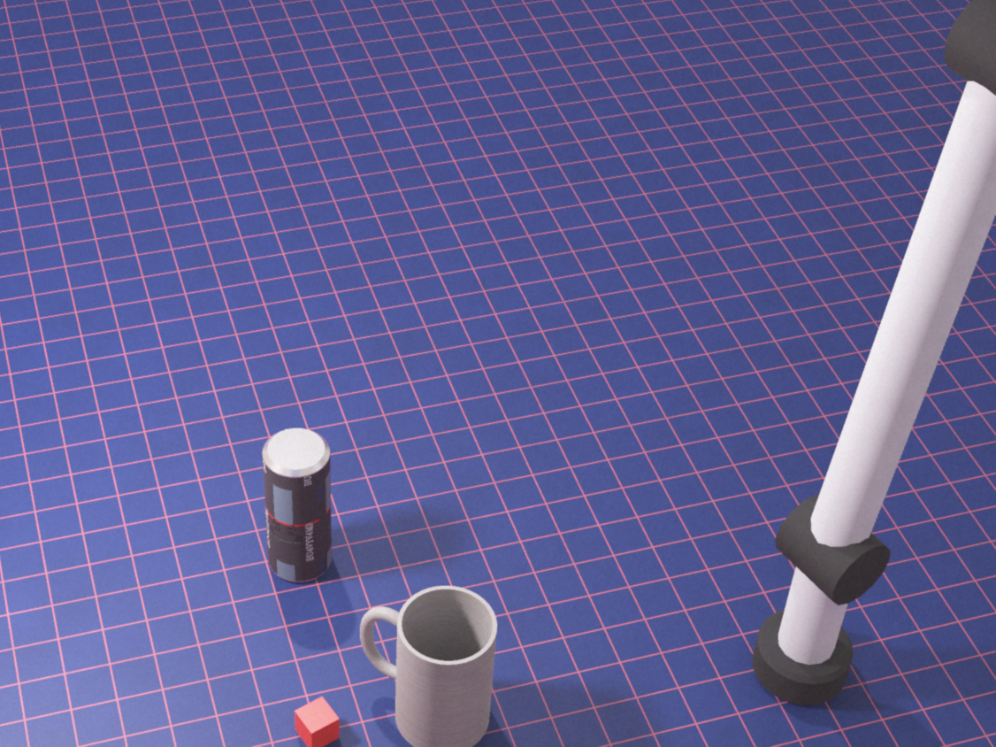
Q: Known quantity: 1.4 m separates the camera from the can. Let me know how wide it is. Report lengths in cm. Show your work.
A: Depth ≈ 140.0 cm (from the question)
Opposite edges: (265, 506), (330, 503)
Apparent size = √((330 − 265)² + (506 − 503)²) = 65 px
Focal length ≈ 1750 px
Actual size = depth × apparent size / focal length = 140.0 × 65 / 1750 = 5.2 cm
